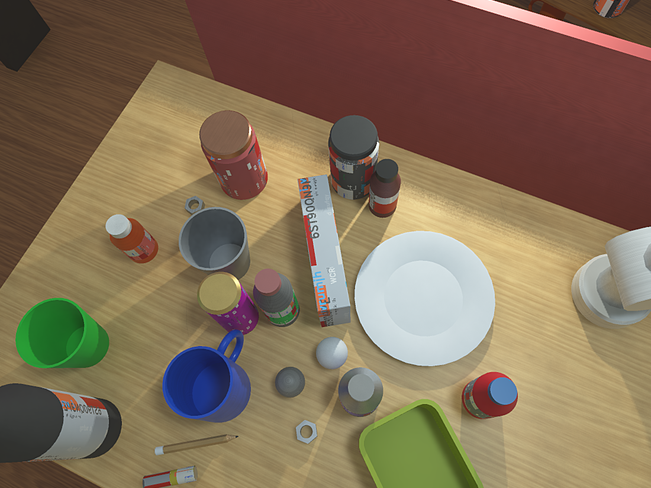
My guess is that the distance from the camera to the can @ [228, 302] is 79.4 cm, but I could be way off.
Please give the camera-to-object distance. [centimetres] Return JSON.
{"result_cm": 61.4}
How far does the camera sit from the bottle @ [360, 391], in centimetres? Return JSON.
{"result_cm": 59.1}
